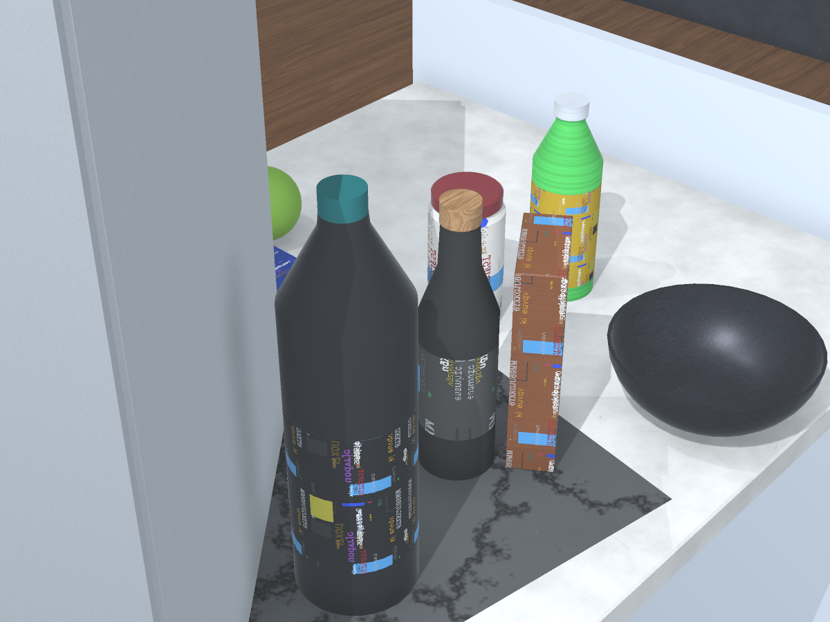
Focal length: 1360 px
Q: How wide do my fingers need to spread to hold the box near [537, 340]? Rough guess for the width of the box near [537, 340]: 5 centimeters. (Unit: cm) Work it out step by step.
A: Distance ≈ 98.2 cm
Edges: (511, 340), (563, 343)
Size in pixels = √((563 - 511)² + (343 - 340)²) = 52 px
Real size = distance × size in pixels / focal length = 98.2 × 52 / 1360 = 3.8 cm
